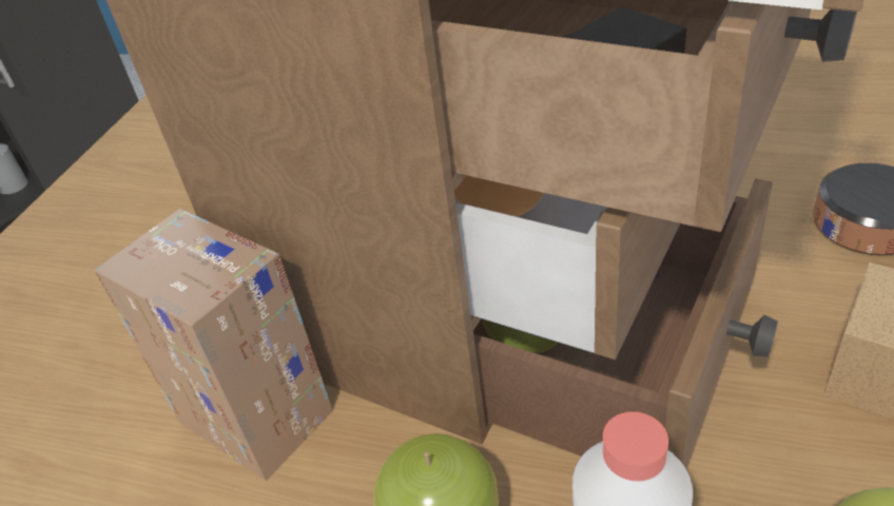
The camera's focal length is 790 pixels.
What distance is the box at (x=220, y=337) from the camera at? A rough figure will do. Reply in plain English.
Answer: It's roughly 0.45 meters from the lens.
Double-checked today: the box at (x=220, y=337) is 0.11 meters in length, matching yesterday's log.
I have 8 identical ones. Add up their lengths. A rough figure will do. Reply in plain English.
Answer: That comes to 0.88 meters.
